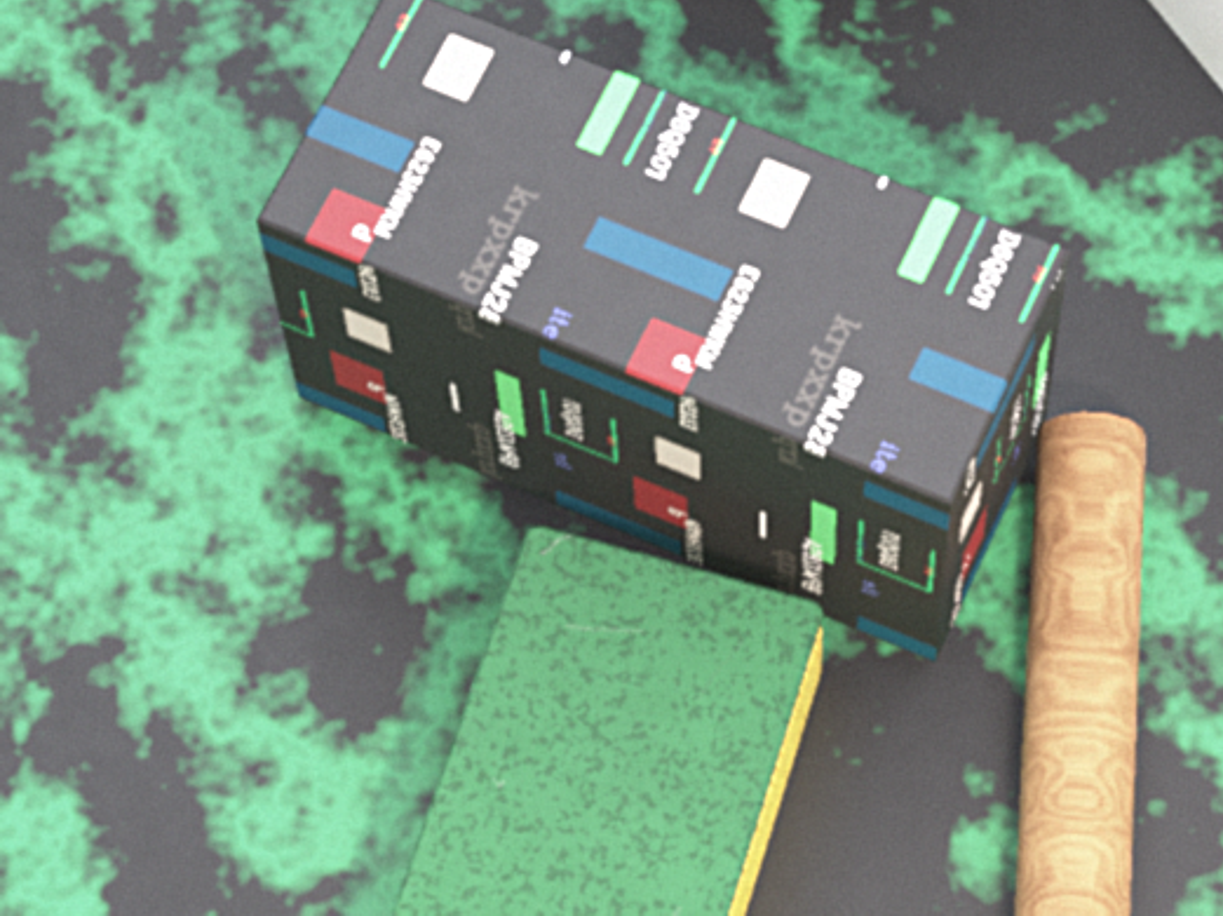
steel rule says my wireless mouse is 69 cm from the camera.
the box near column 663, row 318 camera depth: 88.4 cm.
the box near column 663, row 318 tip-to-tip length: 18.1 cm.
